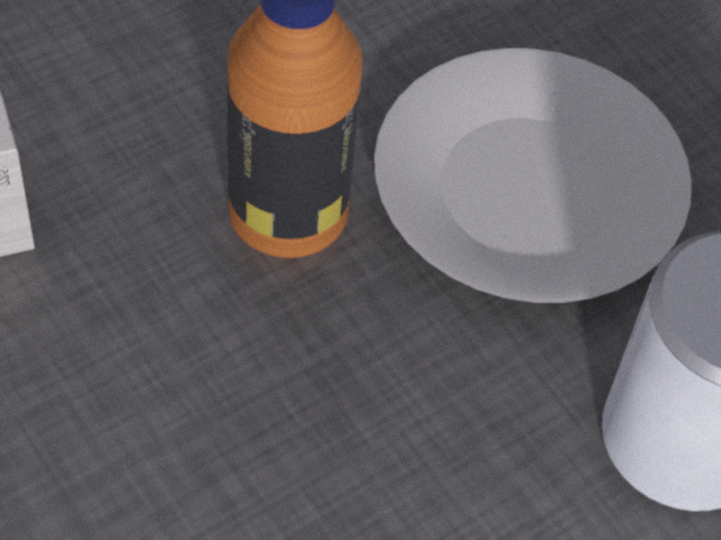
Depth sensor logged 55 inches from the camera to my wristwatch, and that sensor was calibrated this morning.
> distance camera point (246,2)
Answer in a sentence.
The depth is 33.9 inches.
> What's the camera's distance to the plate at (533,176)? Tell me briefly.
Maybe 31.7 inches.
